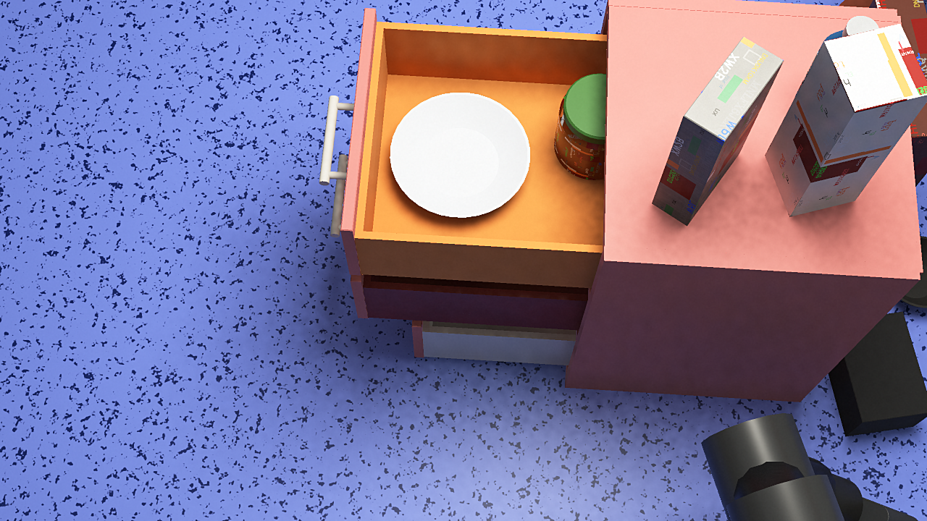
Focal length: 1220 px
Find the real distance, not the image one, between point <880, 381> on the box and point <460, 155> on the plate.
roughly 0.6 m

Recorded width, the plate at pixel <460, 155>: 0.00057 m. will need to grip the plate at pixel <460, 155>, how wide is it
About 0.15 m, going by the photo. Is 0.00057 m a typo?

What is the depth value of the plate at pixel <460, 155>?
roughly 1.36 m

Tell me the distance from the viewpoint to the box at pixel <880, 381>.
roughly 1.5 m

